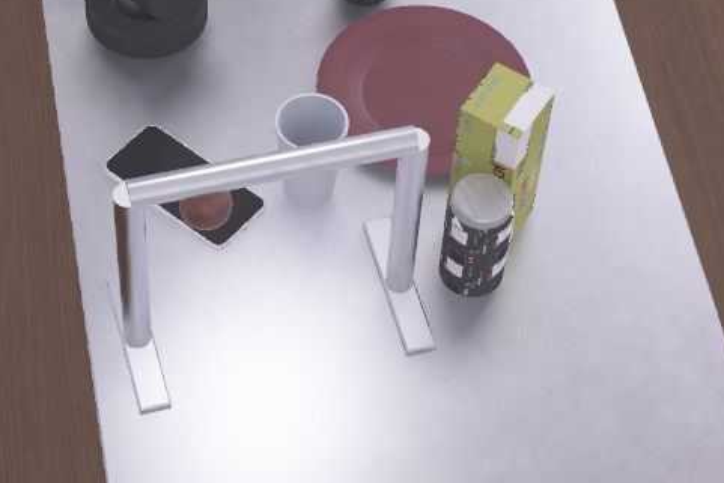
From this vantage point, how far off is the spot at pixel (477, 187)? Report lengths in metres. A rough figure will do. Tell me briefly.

Looks like 2.1 m.

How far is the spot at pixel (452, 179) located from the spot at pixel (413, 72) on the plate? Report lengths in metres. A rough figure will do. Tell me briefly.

About 0.2 m.

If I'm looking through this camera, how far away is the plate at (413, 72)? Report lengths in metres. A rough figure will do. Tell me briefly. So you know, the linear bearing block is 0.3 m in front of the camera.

2.3 m from the camera.

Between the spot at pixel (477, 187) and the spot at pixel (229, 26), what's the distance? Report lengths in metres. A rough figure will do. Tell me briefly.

About 0.4 m, straight-line.

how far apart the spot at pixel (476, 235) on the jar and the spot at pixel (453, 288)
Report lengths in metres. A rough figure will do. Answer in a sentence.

My estimate is 0.1 m.

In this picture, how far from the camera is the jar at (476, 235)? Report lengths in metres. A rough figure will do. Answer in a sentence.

I'd say 2.1 m.

